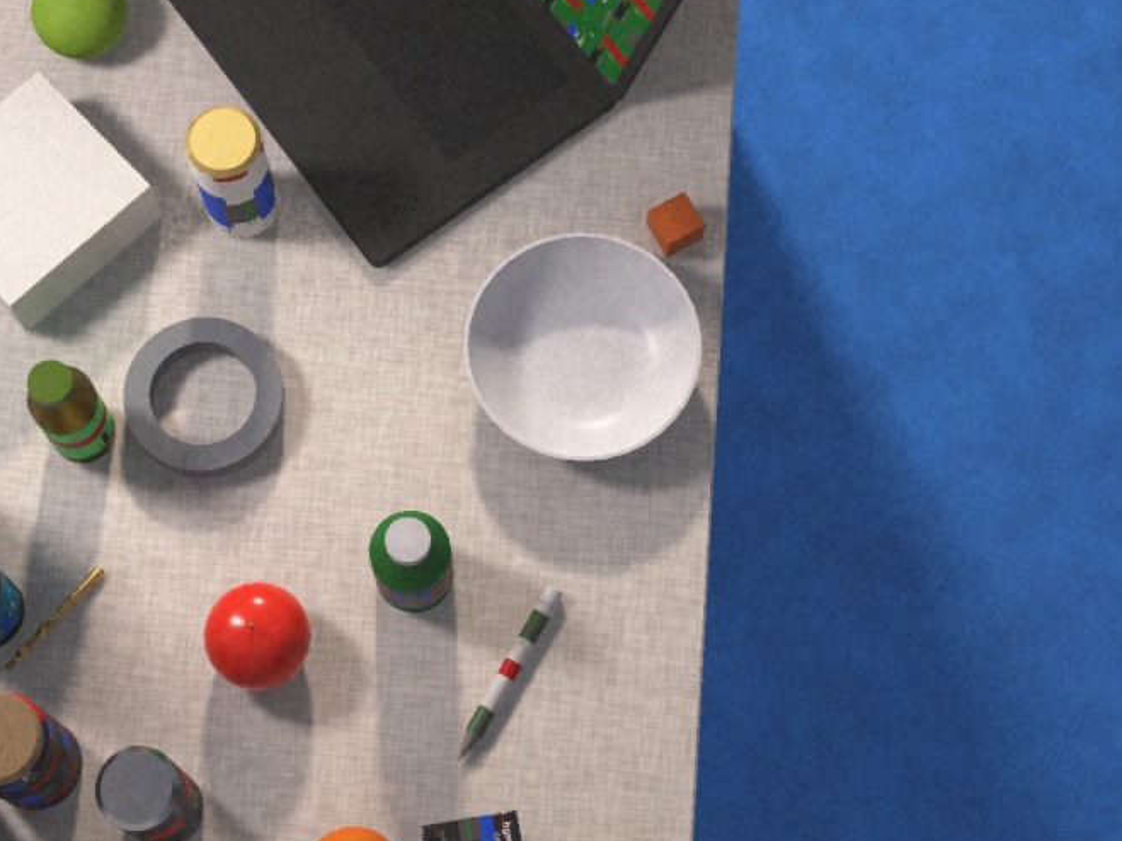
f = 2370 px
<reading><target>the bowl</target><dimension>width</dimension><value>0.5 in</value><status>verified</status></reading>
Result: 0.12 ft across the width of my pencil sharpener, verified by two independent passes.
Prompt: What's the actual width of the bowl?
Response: It looks closer to 0.5 ft, so I'd double-check that 0.5 in.

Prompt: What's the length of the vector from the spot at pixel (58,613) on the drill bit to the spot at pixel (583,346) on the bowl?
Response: 1.4 ft

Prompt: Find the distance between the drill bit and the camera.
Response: 5.4 ft

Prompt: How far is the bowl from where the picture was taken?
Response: 5.6 ft

